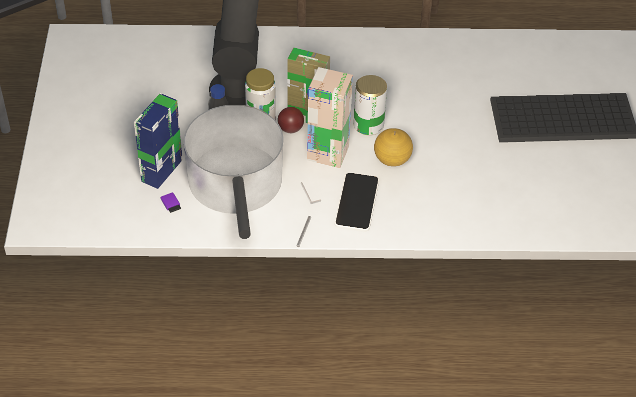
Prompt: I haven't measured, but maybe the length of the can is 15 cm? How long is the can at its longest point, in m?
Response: 0.13

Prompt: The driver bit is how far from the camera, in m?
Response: 2.54

